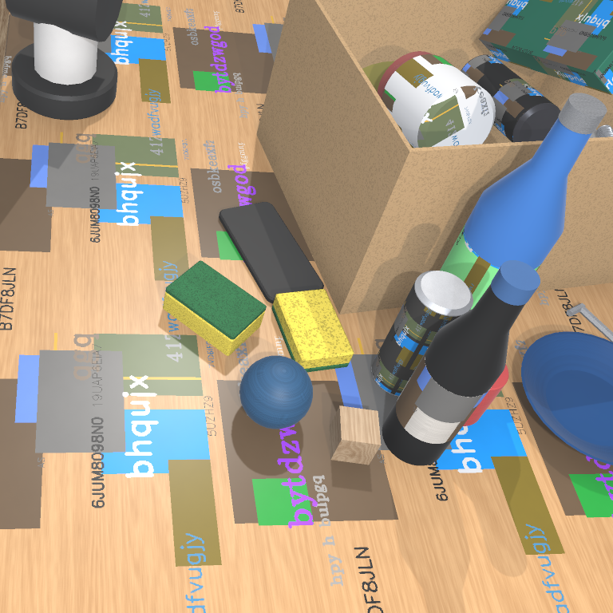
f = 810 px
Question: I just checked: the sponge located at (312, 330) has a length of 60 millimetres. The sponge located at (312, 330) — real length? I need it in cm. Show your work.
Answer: Physical span = 6.0 cm (your figure)
No estimate is needed, so the answer is 6.0 cm.
